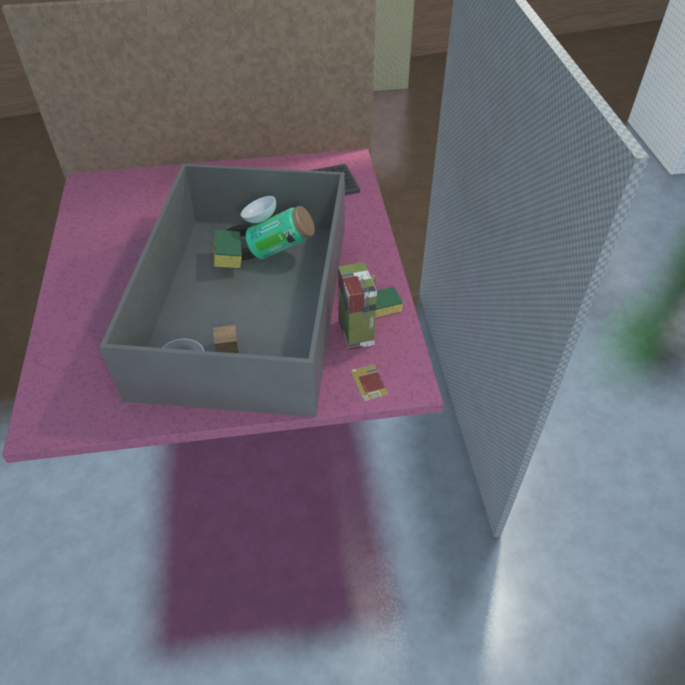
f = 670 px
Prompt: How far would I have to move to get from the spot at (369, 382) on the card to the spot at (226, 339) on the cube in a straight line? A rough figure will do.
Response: ~0.3 m

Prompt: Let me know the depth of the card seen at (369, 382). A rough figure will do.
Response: ~1.4 m

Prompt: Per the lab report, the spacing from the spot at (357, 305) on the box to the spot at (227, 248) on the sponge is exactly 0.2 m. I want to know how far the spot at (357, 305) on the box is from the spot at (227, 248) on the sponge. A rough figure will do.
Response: 0.2 m

